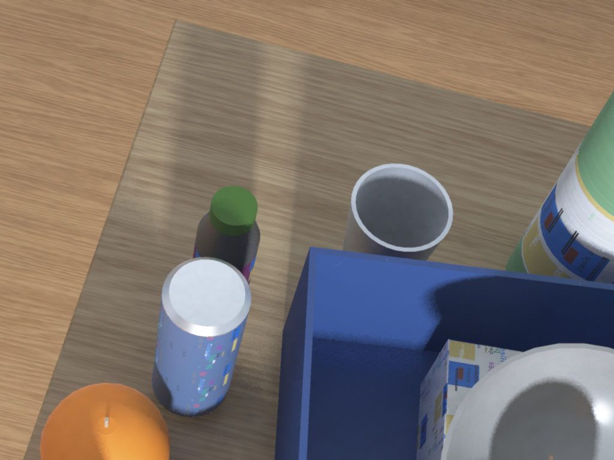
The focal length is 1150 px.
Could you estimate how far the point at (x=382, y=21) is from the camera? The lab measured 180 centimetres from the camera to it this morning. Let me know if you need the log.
180 centimetres.
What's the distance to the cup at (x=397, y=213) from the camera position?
Approx. 72.4 centimetres.
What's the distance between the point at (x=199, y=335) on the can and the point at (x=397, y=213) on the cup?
Approx. 18.9 centimetres.
